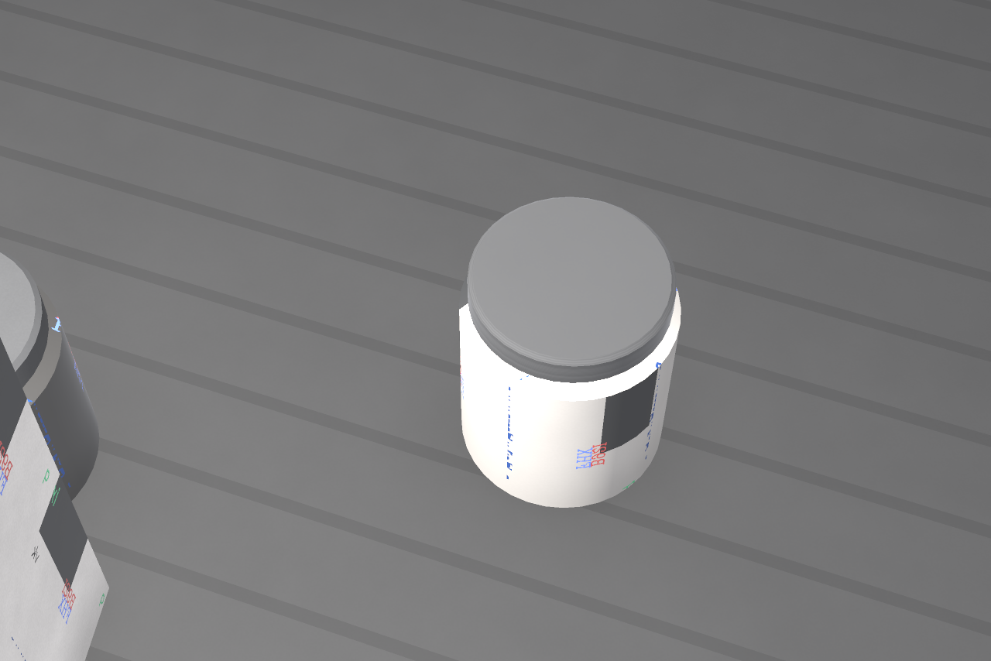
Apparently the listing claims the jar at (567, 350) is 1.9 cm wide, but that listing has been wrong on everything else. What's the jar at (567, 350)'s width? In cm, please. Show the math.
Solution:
Distance ≈ 61.3 cm
Opposite edges: (460, 352), (675, 352)
Apparent size = 675 - 460 = 215 px
Focal length ≈ 1650 px
Real size = distance × apparent size / focal length = 61.3 × 215 / 1650 = 8.0 cm
